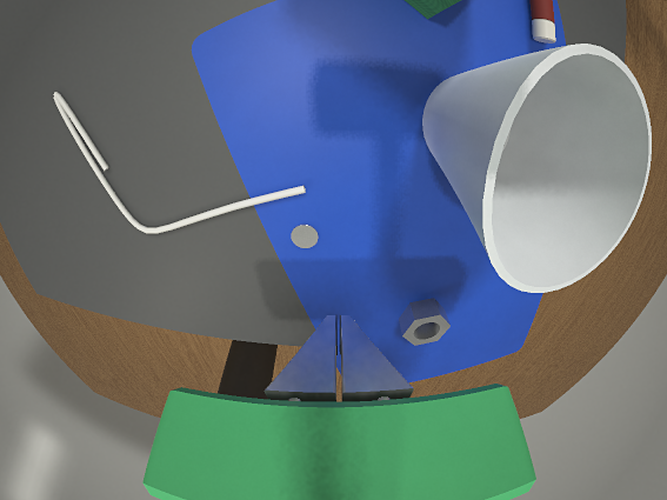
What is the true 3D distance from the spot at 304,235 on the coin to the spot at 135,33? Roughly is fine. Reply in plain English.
In the real scene, the spot at 304,235 on the coin and the spot at 135,33 are separated by 0.19m, point to point.

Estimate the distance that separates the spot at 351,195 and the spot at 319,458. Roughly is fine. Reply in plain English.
Measured in 3D, the distance from the spot at 351,195 to the spot at 319,458 is 0.14m.

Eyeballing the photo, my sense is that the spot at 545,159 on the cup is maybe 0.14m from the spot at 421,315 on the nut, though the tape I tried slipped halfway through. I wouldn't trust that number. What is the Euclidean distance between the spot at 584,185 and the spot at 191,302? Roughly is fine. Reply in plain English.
The spot at 584,185 and the spot at 191,302 are 0.3m apart.

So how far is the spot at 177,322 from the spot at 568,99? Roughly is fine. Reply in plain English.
Straight-line distance, the spot at 177,322 to the spot at 568,99: 0.36m.

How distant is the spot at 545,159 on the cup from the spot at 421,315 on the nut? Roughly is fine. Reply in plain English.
The spot at 421,315 on the nut and the spot at 545,159 on the cup are 0.15m apart.

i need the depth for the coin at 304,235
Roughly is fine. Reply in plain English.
The camera is separated from the coin at 304,235 by 0.18m.

